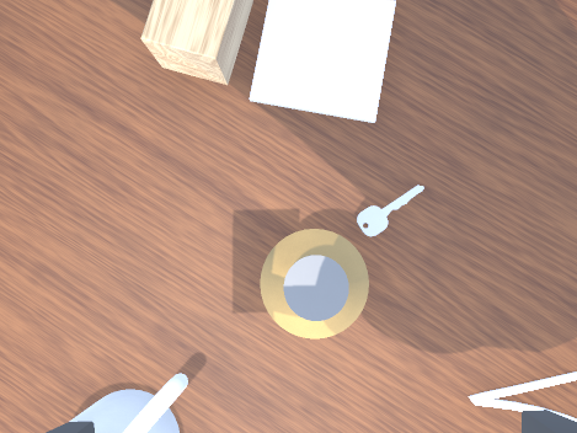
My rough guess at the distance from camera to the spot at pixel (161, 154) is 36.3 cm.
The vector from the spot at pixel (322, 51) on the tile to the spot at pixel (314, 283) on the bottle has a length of 19.7 cm.
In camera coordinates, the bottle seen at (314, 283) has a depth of 23.8 cm.
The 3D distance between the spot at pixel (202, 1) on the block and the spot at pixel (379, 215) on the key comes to 18.3 cm.
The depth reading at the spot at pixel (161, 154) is 36.9 cm.
